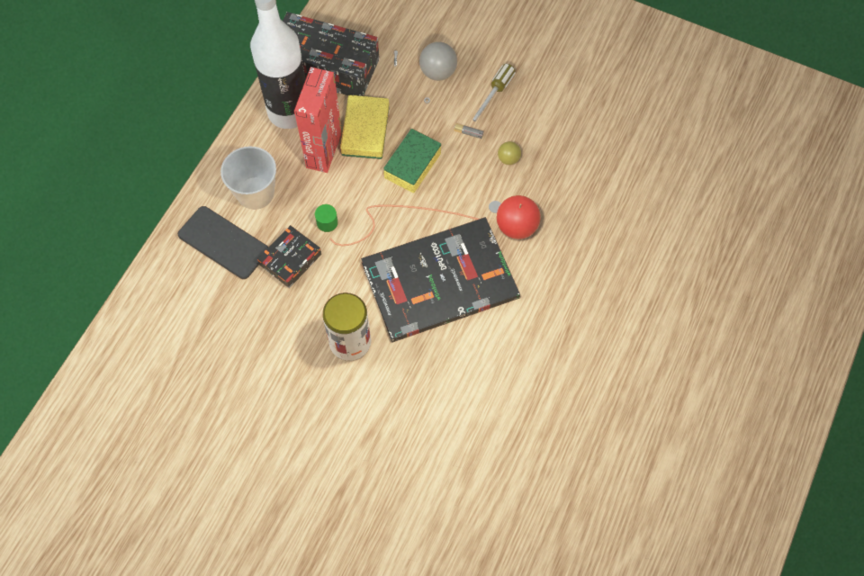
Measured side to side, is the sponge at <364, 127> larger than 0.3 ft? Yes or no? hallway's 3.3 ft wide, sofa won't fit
No.
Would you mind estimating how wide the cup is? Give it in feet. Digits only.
0.3
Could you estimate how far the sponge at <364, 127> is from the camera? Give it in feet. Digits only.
5.7
